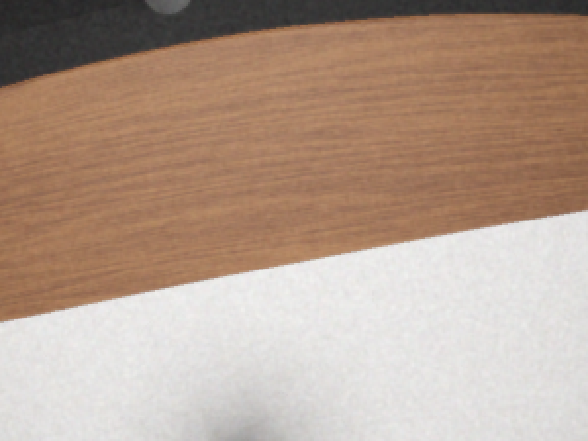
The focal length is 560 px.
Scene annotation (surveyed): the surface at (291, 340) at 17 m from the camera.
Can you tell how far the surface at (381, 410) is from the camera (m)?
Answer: 0.266 m
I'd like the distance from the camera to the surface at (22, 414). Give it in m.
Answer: 0.251 m
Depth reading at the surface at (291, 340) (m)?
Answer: That 17 m doesn't fit this picture. I'd estimate 0.257 m.
